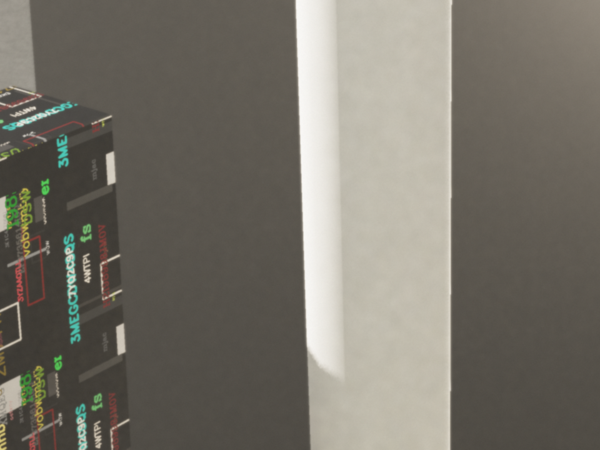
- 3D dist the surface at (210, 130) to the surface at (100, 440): 40 centimetres.
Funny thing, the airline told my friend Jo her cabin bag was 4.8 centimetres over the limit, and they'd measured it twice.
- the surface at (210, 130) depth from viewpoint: 119.4 centimetres.
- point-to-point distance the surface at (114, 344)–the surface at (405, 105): 24.8 centimetres.
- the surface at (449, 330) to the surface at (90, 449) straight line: 21.7 centimetres.
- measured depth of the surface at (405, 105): 60.8 centimetres.
